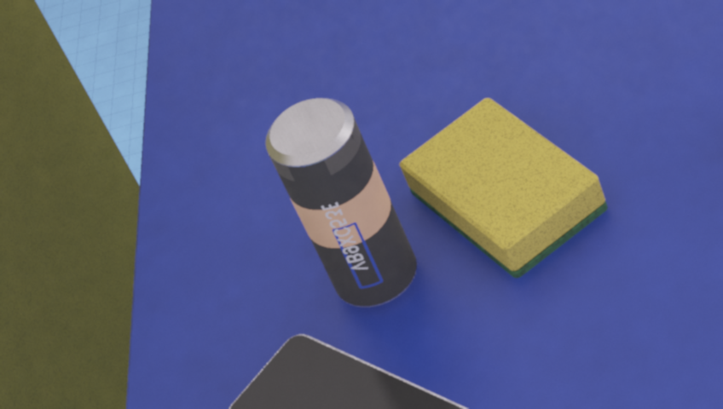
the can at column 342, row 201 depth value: 116 cm
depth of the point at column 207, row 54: 144 cm
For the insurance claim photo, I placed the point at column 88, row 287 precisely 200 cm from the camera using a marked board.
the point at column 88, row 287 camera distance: 200 cm
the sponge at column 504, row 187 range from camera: 127 cm
